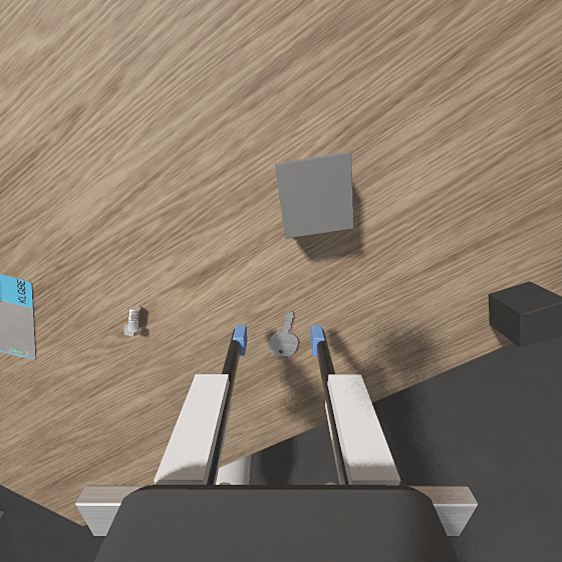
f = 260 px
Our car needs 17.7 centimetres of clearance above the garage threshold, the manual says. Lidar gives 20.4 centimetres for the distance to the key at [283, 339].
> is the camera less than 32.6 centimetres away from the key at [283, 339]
yes
